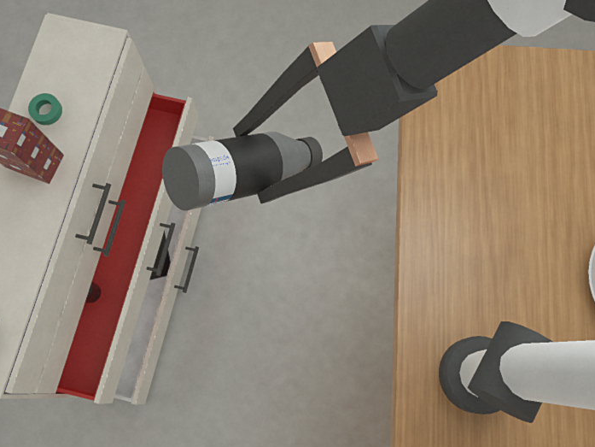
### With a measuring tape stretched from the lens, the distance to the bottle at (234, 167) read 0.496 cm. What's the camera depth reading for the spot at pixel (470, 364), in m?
0.761 m

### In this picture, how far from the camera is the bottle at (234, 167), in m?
0.496 cm can't be right. It looks like about 0.496 m.

